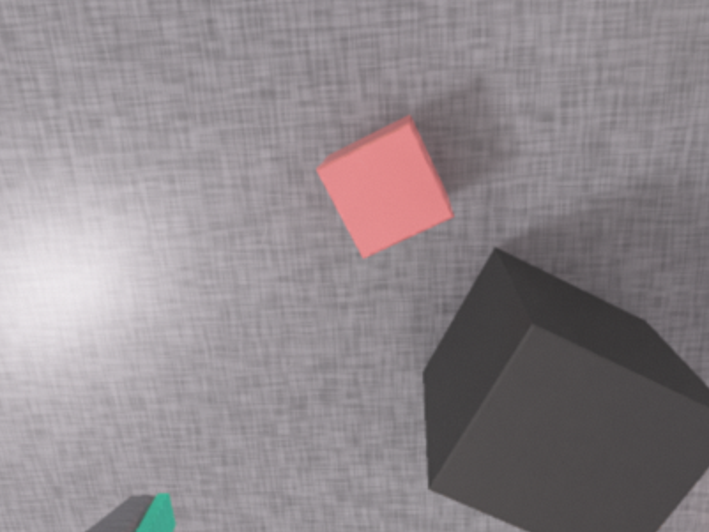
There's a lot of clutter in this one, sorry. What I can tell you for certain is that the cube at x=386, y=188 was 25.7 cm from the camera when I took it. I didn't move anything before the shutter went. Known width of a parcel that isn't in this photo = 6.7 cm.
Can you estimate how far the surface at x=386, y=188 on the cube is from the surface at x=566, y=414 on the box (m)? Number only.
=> 0.119
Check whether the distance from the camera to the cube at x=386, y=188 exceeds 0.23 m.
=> Yes
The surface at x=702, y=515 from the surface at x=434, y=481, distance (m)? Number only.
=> 0.223
